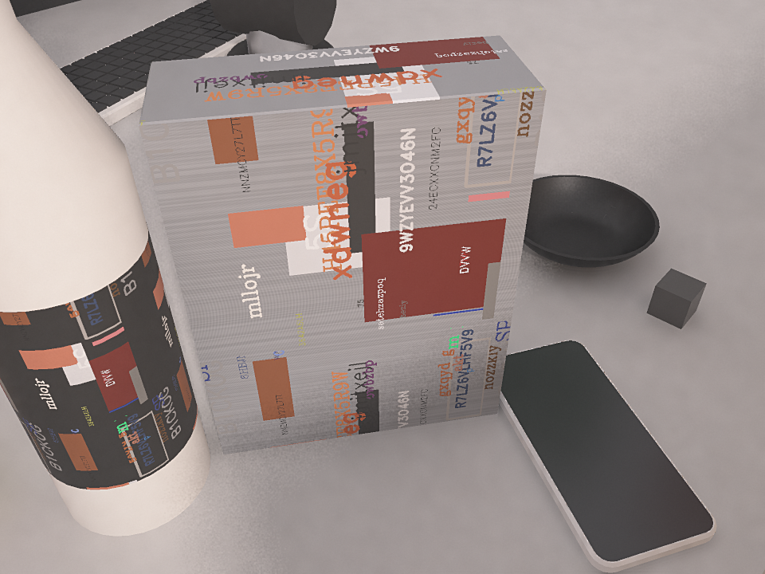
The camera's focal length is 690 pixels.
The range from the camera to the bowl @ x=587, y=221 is 21.3 inches.
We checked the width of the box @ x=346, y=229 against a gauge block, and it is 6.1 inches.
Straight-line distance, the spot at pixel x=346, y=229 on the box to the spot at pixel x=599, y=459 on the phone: 7.3 inches.
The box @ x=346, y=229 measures 6.1 inches across.
